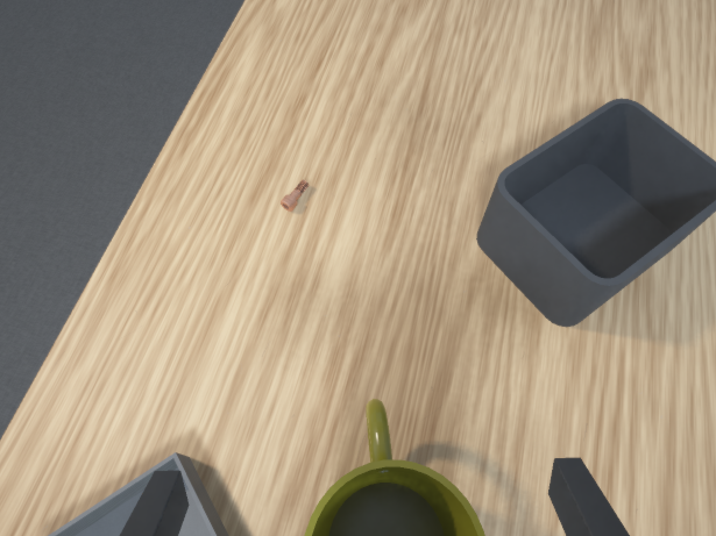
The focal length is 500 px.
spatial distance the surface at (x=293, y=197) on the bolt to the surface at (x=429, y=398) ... 19 centimetres
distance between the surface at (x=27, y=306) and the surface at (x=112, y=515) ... 115 centimetres
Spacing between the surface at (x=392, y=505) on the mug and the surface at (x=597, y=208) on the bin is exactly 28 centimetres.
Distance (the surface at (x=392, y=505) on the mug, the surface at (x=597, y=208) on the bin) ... 28 centimetres
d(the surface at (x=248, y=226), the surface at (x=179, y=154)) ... 10 centimetres
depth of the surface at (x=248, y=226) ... 41 centimetres
